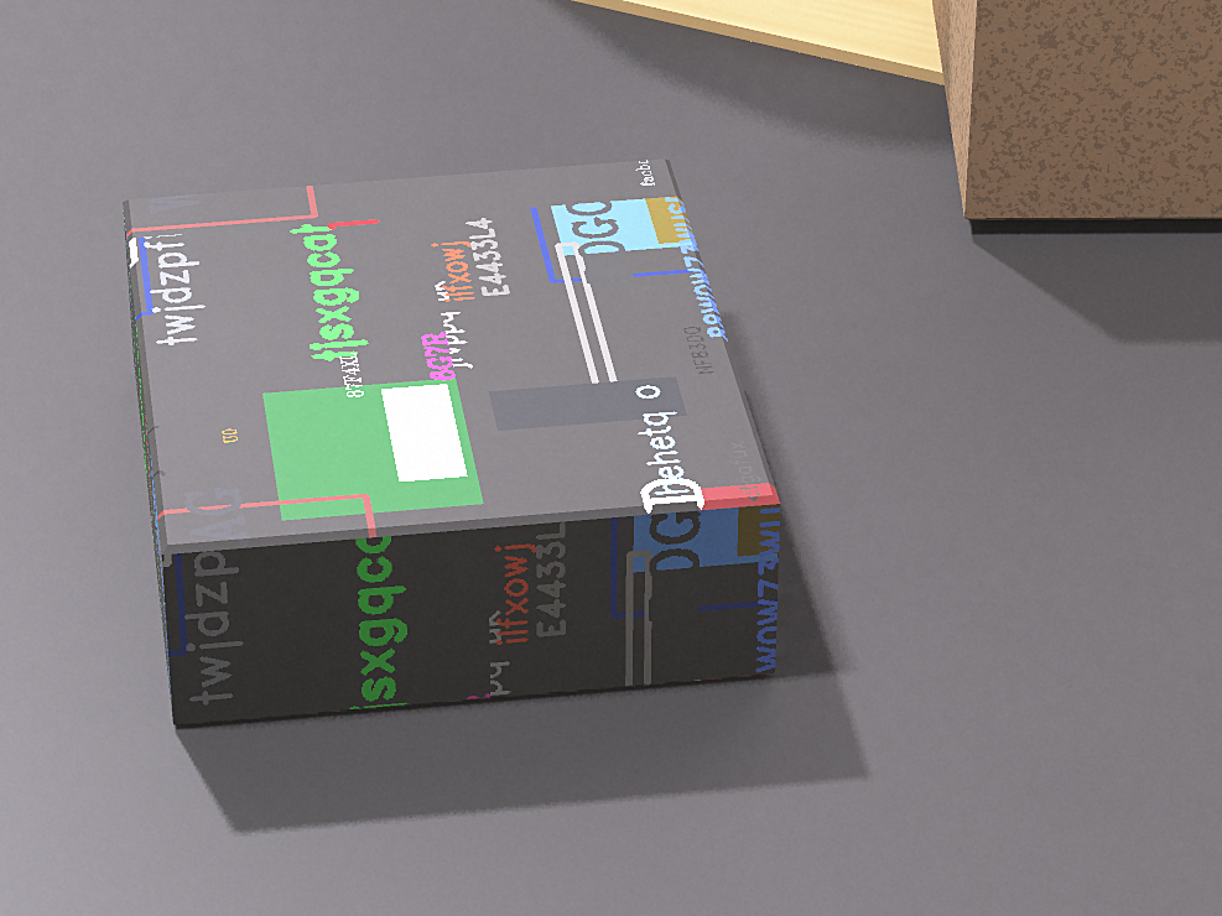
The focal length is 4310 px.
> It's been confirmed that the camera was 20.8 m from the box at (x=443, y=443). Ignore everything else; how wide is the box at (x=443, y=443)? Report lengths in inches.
2.9 inches
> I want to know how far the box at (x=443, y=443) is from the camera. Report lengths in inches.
Roughly 20.8 inches. The 20.8 m figure must have the wrong number or unit.
